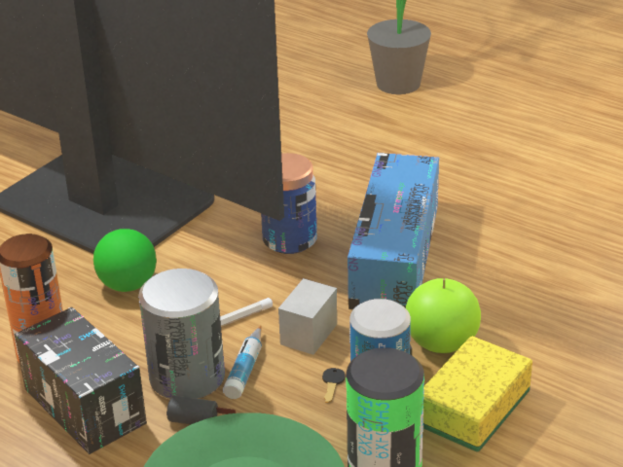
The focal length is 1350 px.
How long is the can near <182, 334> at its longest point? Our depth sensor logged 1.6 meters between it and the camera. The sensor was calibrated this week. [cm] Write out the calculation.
Depth ~ 160.0 cm (your figure)
Edges: (176, 268), (187, 396)
Apparent size = sqrt((187 - 176)**2 + (396 - 268)**2) = 128 px
Real size = depth * apparent size / focal length = 160.0 * 128 / 1350 = 15.2 cm
